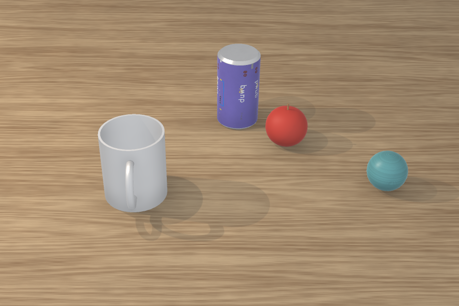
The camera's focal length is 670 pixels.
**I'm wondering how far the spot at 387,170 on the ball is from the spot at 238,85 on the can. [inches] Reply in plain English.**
It's about 10.3 inches.

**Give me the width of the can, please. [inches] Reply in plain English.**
2.5 inches wide.

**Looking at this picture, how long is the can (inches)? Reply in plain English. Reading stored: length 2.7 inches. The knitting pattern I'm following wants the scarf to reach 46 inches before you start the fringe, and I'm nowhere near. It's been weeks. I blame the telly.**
2.7 inches.

